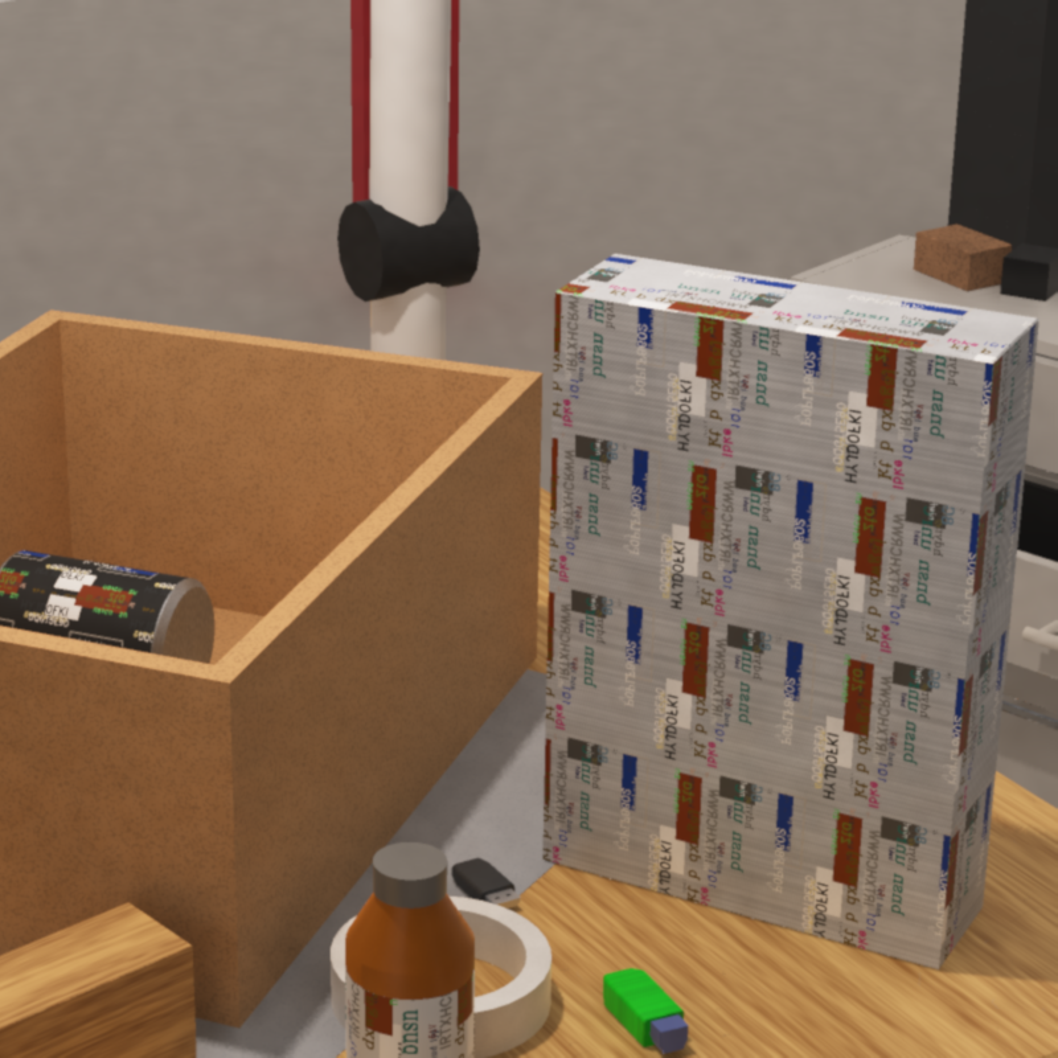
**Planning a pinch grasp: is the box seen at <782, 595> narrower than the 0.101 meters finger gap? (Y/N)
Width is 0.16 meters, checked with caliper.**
N

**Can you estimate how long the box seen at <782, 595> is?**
0.232 meters.

